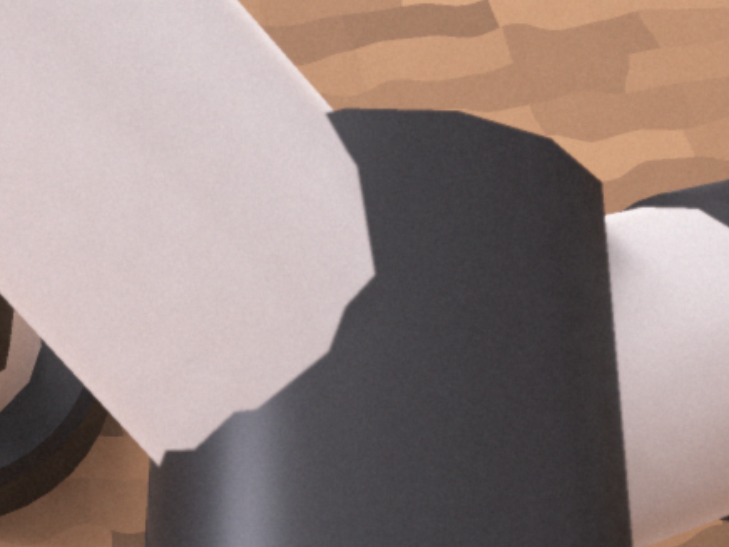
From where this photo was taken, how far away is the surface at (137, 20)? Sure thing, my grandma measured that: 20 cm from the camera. According to the information above, 20 cm.
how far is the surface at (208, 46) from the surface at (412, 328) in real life Straight line: 4.9 cm.
